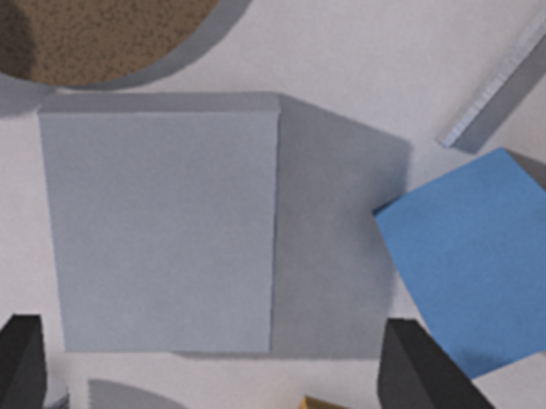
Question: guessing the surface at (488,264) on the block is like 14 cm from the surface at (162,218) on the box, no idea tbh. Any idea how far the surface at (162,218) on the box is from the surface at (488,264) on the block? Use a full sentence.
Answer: As the crow flies, the surface at (162,218) on the box to the surface at (488,264) on the block is 8.5 cm.

